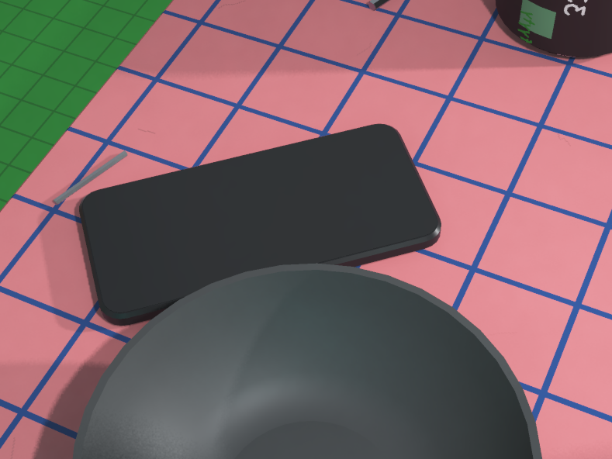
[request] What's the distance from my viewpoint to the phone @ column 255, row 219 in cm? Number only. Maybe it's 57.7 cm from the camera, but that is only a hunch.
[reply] 47.6
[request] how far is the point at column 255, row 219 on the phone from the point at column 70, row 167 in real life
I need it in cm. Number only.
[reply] 9.7
